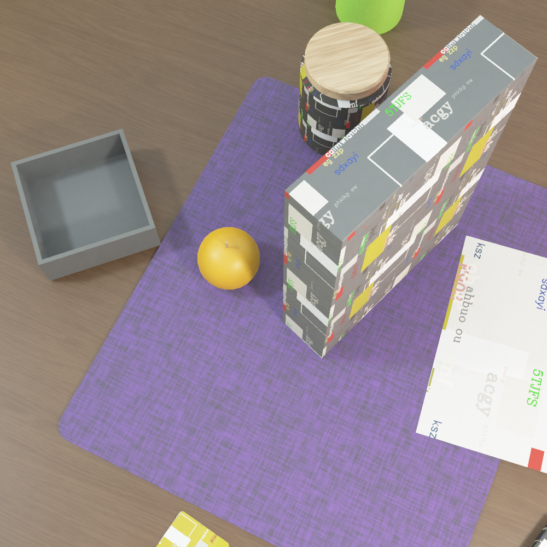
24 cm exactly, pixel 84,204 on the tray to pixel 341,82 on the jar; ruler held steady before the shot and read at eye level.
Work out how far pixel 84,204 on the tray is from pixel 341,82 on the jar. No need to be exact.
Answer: 24 cm
